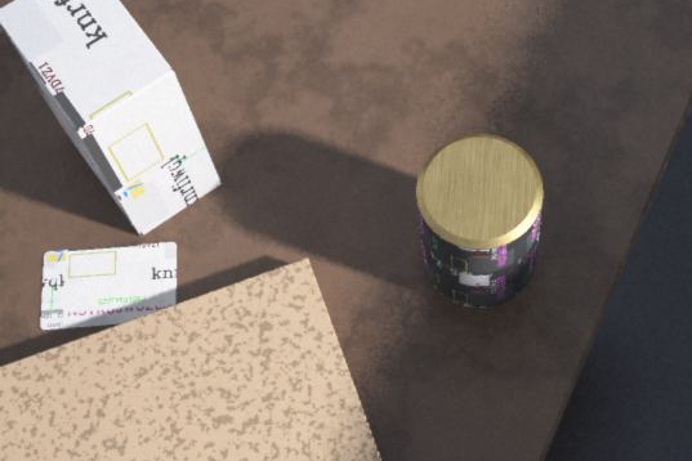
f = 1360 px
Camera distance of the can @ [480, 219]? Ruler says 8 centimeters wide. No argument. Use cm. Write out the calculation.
Actual span ≈ 8.0 cm (from the question)
Opposite edges: (419, 220), (539, 220)
Apparent span = 539 − 419 = 120 px
Distance from the camera = focal length × actual span ÷ apparent span = 1360 × 8.0 ÷ 120 = 90.7 cm
